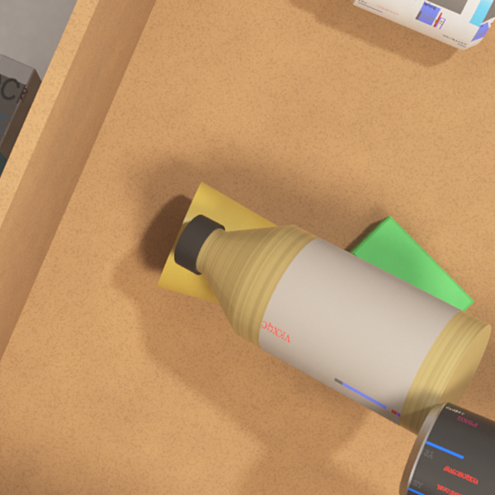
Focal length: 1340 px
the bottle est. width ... 6 centimetres
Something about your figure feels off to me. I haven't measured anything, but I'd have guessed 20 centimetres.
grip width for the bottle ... 6 centimetres
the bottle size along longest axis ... 17 centimetres
